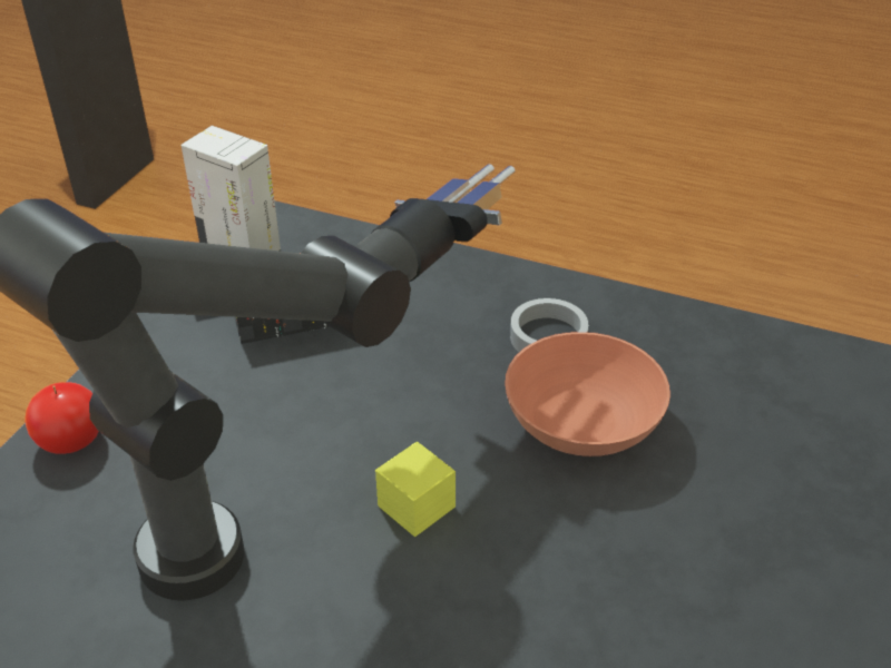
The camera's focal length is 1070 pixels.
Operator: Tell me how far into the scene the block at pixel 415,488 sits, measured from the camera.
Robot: Looks like 1047 mm.
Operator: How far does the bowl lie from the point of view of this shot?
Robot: Roughly 1224 mm.
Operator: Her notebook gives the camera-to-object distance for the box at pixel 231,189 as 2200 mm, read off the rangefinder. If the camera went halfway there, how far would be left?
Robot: Going by the figure you gave, it's 1100 mm.
